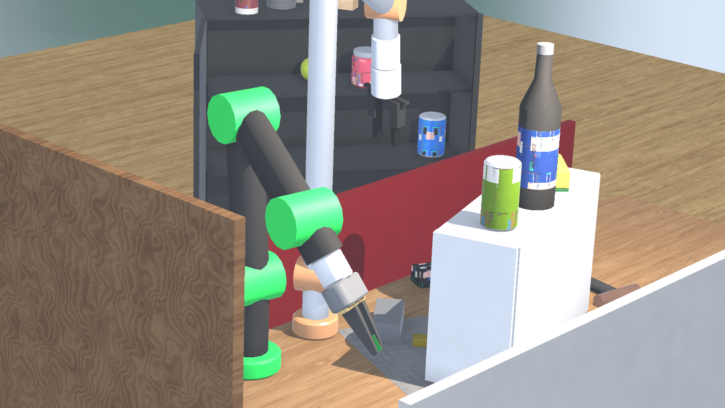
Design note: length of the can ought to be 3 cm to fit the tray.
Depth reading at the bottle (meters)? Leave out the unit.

2.97

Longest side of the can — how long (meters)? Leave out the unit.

0.13

